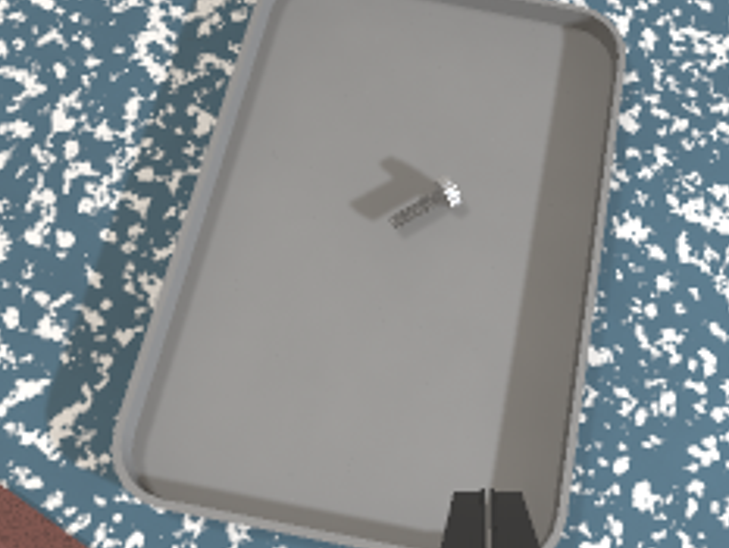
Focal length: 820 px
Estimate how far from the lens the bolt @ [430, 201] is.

13.4 in

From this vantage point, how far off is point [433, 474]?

12.4 in

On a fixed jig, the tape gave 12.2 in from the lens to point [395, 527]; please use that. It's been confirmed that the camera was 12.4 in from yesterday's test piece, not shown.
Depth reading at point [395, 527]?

12.2 in

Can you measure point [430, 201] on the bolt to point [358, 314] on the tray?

2.2 in

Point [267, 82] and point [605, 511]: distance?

9.2 in

